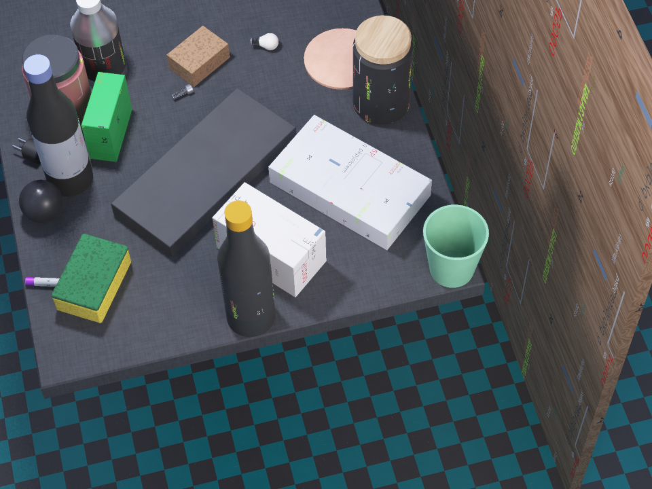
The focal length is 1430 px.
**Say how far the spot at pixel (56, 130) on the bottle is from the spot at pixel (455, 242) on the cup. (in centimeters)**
51 cm

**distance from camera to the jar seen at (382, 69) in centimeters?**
179 cm

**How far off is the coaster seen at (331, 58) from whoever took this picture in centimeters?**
195 cm

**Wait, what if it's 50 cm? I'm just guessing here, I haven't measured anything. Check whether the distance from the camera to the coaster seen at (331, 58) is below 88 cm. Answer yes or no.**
no

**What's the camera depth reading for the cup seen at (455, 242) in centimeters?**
177 cm

